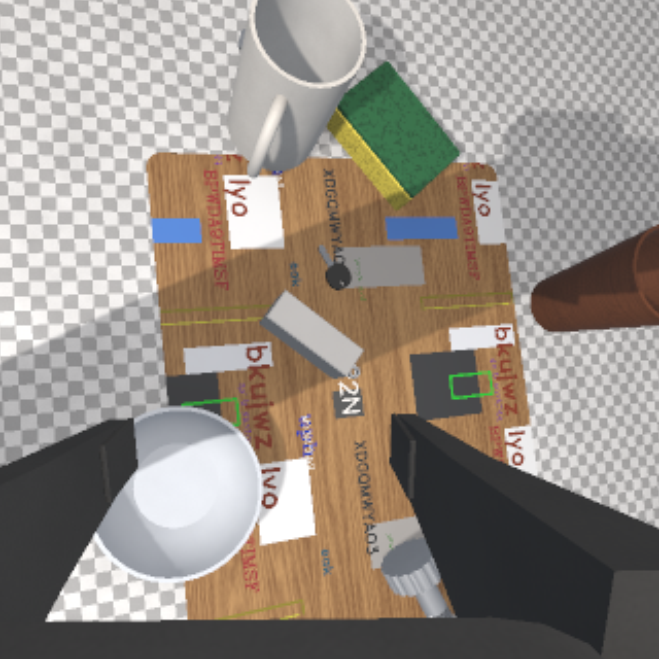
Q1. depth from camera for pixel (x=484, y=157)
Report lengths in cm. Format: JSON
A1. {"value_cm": 48.4}

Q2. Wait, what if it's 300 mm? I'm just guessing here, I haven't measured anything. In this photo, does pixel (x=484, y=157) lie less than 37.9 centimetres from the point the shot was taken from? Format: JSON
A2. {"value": false}

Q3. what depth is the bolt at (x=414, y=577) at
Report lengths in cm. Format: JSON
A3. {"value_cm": 33.7}

